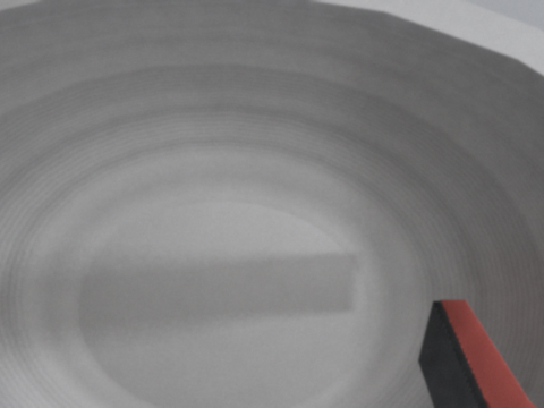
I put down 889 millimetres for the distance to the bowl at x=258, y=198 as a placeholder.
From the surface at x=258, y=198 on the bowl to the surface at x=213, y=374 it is 50 millimetres.
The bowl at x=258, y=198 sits 103 millimetres from the camera.
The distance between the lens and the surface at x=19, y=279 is 109 millimetres.
